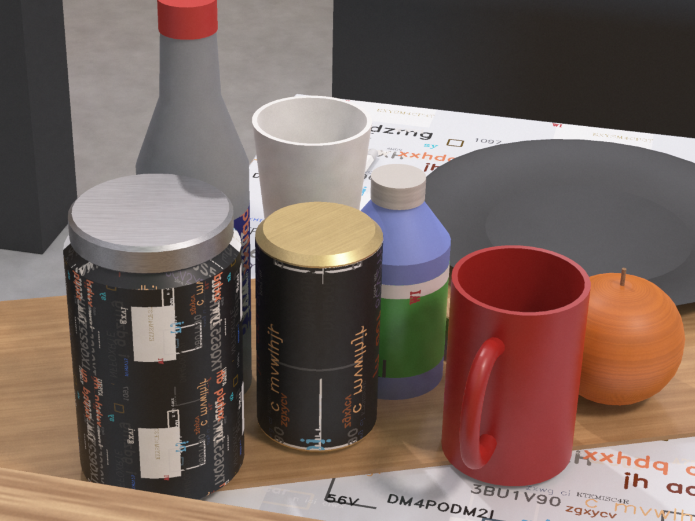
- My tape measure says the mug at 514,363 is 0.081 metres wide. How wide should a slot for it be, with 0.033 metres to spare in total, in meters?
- That comes to 0.114 metres.
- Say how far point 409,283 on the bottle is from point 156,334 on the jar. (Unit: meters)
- I get 0.195 metres.
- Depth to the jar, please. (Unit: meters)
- 0.855 metres from the camera.
